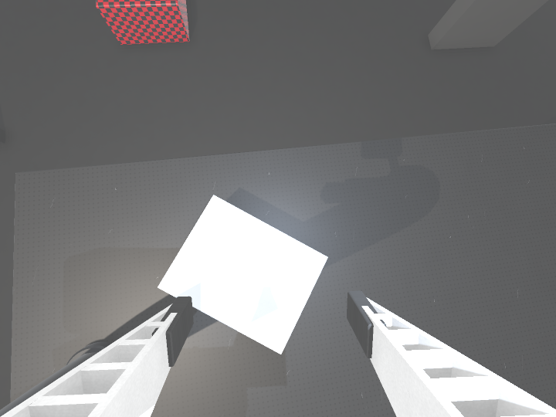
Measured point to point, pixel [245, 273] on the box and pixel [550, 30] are 261.8 centimetres apart.
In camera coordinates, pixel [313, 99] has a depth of 145.6 centimetres.
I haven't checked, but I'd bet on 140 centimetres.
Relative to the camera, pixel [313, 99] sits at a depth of 145.6 centimetres.
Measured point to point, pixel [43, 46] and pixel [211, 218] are 173.6 centimetres apart.
